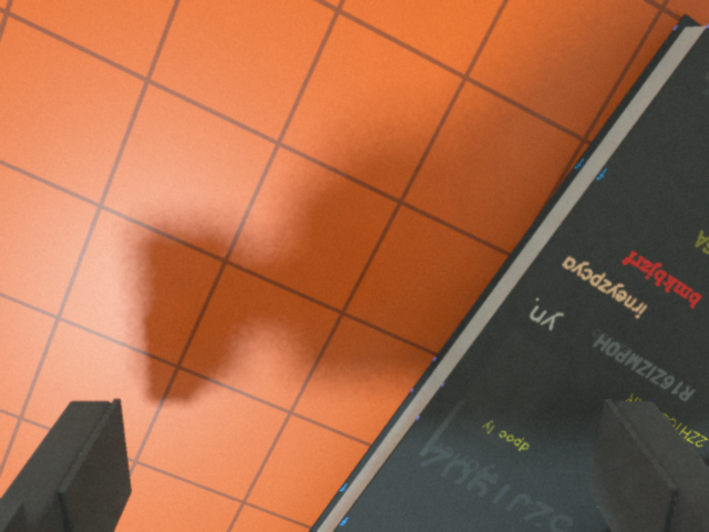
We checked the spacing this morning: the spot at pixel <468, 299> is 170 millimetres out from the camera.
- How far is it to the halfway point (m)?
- 0.085 meters.
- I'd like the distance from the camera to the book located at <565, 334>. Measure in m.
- About 0.157 meters.
